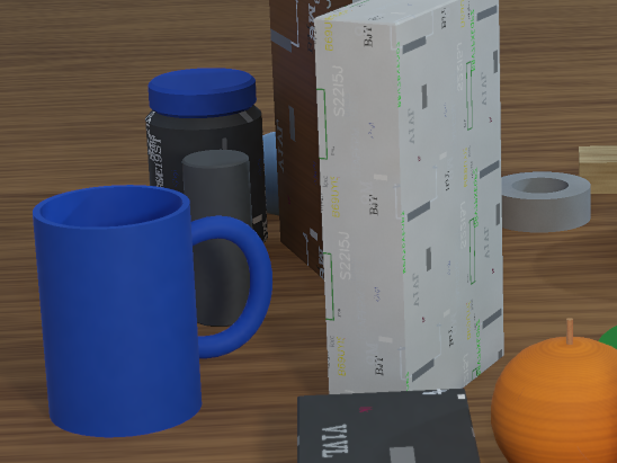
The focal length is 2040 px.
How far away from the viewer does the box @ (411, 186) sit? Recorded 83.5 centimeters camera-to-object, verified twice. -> 83.5 centimeters
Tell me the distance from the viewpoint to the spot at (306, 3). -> 102.1 centimeters
